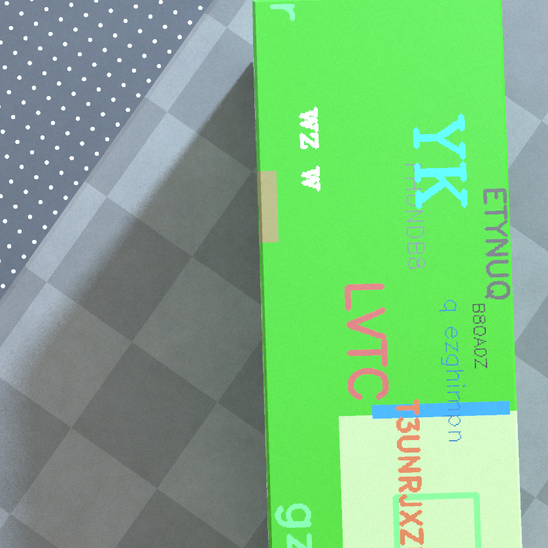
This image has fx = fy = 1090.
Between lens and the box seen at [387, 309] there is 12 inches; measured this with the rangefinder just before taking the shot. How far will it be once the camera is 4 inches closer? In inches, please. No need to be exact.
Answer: That would be 8 inches.
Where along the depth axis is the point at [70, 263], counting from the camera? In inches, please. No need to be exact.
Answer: The depth is 15 inches.
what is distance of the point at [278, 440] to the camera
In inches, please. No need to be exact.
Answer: It's 12 inches away.
